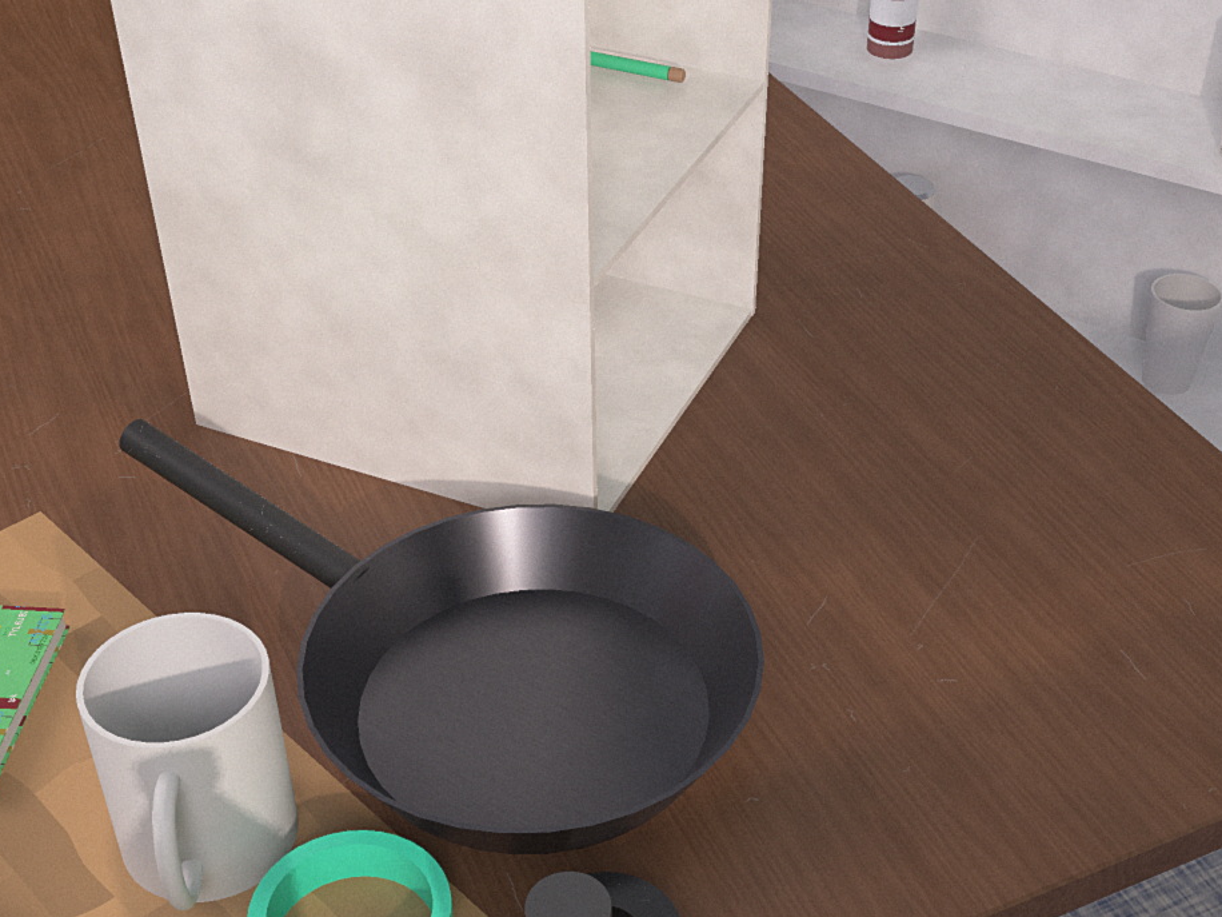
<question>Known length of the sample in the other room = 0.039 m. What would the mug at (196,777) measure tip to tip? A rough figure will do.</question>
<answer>about 0.14 m</answer>
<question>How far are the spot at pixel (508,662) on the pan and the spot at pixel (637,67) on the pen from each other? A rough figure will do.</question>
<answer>about 0.41 m</answer>
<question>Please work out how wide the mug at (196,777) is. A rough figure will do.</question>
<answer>about 0.08 m</answer>
